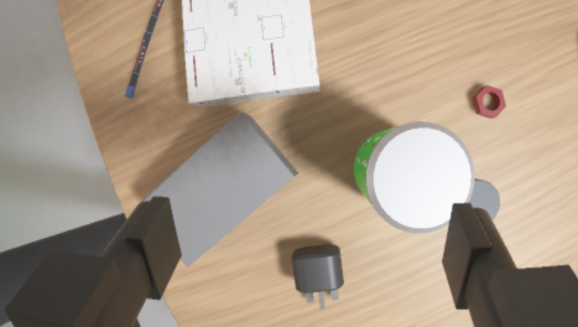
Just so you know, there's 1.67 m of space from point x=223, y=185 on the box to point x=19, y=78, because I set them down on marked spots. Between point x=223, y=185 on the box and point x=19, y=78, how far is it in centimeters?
167 cm
